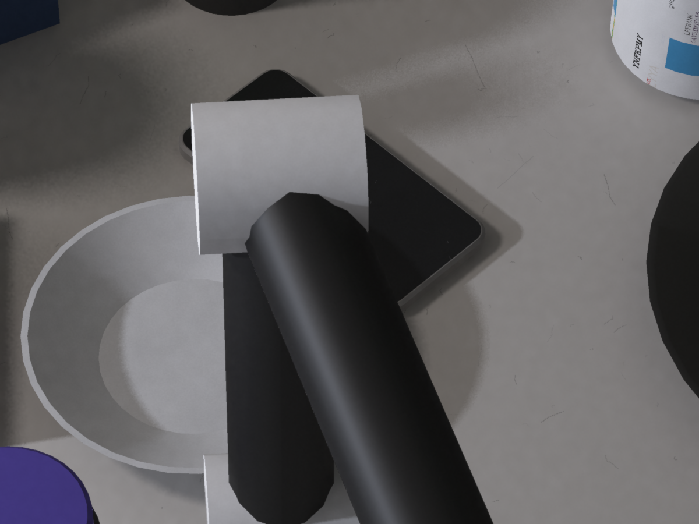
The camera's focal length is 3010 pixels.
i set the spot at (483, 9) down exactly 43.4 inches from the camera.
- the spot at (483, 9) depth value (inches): 43.4
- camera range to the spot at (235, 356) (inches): 31.4
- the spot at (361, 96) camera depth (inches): 42.3
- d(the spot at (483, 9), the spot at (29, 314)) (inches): 8.6
